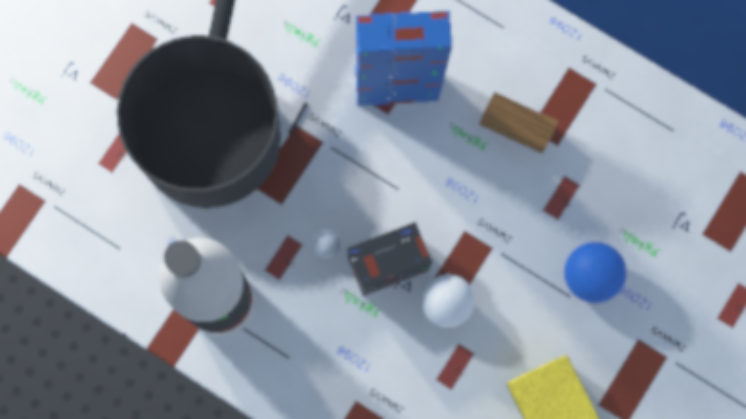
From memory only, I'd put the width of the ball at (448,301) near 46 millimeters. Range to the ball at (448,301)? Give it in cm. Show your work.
Real span ≈ 5.3 cm
Endpoints: (423, 301), (473, 301)
Span in pixels = 473 − 423 = 50 px
Focal length ≈ 1120 px
Depth = focal length × real span ÷ span in pixels = 1120 × 5.3 ÷ 50 = 118.7 cm
